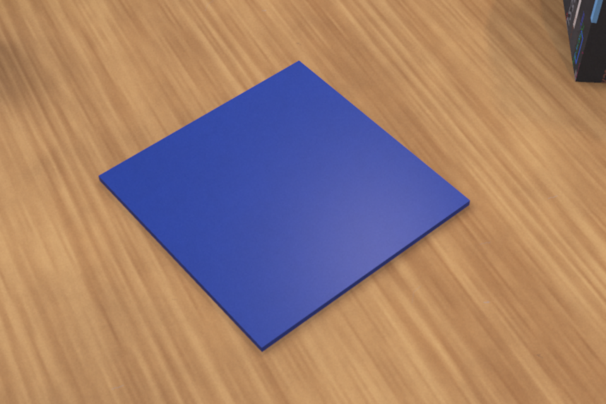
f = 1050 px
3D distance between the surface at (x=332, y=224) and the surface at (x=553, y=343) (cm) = 9.4
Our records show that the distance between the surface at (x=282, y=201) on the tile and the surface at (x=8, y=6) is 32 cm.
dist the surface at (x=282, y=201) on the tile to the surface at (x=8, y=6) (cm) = 32
